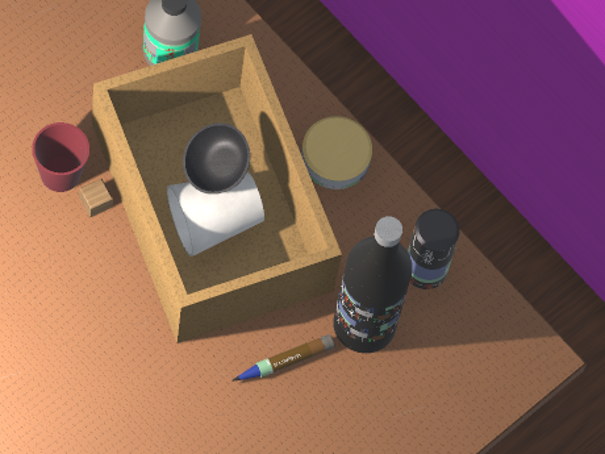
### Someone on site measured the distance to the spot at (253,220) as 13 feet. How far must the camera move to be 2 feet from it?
11 feet

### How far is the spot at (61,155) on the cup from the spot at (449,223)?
around 1.6 feet

